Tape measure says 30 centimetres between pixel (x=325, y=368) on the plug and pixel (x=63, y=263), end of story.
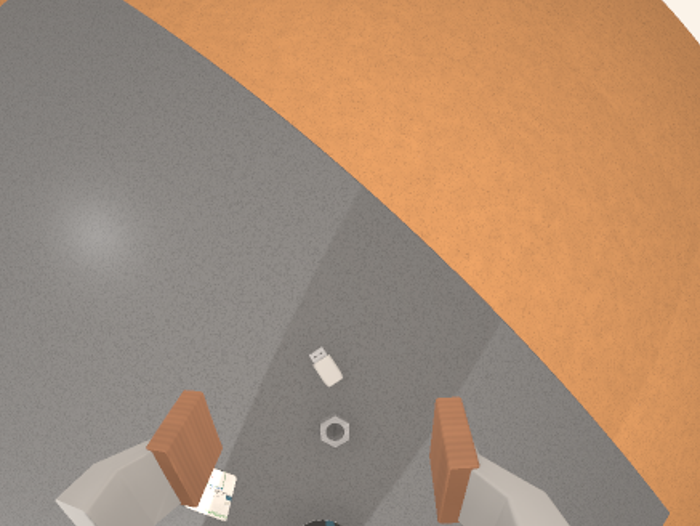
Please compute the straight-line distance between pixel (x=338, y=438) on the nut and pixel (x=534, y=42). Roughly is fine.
About 189 centimetres.

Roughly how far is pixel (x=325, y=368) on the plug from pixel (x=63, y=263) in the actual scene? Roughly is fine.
30 centimetres.

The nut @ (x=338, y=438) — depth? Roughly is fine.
About 29 centimetres.

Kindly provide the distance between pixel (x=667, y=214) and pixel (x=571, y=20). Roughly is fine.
About 123 centimetres.

